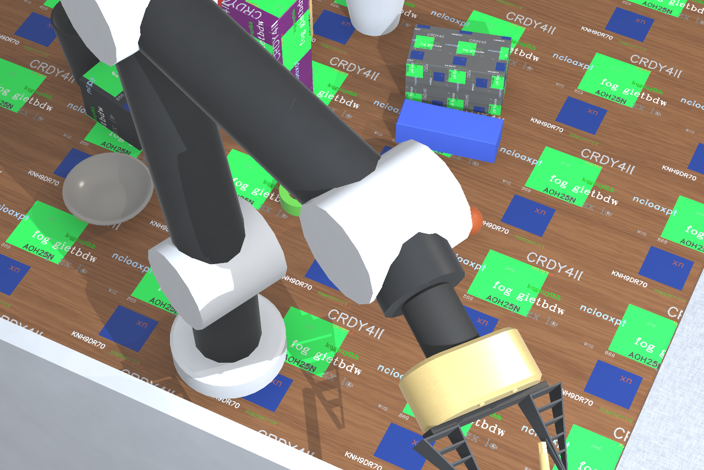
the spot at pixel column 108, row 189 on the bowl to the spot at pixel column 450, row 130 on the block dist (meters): 0.4
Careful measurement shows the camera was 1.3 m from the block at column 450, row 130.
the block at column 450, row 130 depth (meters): 1.3
